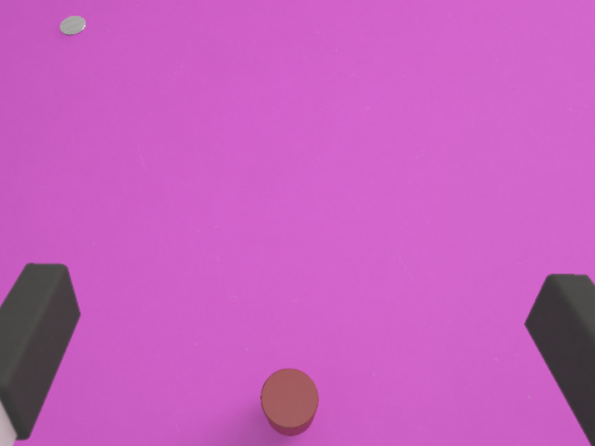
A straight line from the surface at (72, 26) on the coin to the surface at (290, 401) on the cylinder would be 16 inches long.
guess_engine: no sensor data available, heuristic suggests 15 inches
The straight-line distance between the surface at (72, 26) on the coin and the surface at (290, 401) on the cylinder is 16 inches.
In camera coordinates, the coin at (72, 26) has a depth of 19 inches.
